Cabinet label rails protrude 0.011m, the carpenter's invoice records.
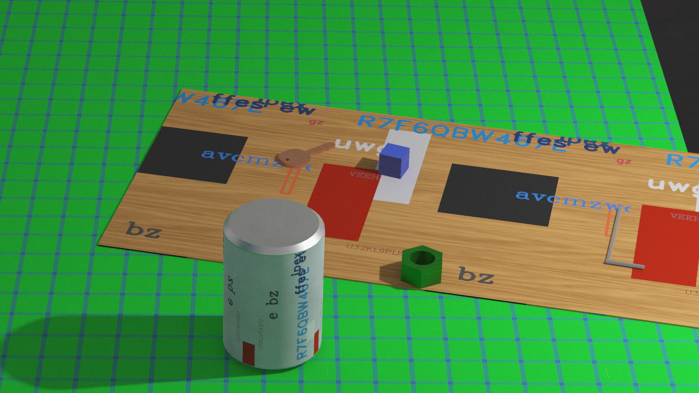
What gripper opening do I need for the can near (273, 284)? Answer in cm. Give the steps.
Distance from the camera ~ 157.1 cm
Edge pixels: (223, 284), (322, 284)
Size in the image = 322 - 223 = 99 px
Focal length ~ 2140 px
Actual size = distance from the camera * size in the image / focal length = 157.1 * 99 / 2140 = 7.3 cm
